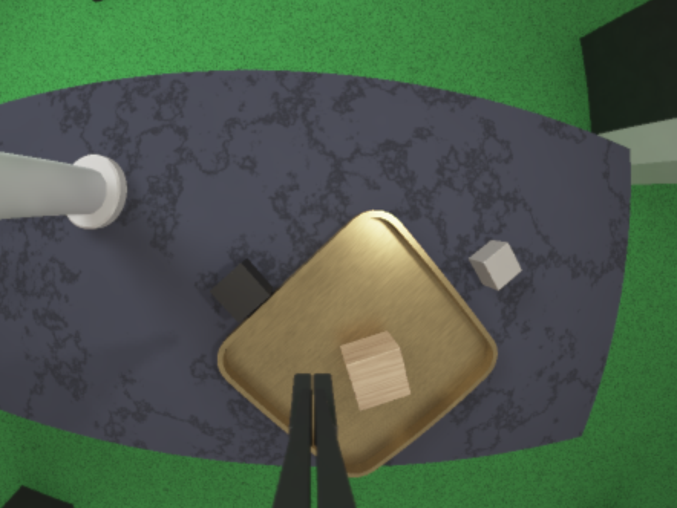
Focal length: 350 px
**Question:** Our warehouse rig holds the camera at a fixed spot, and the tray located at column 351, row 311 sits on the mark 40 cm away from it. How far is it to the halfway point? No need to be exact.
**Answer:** Going by the figure you gave, it's 20 cm.

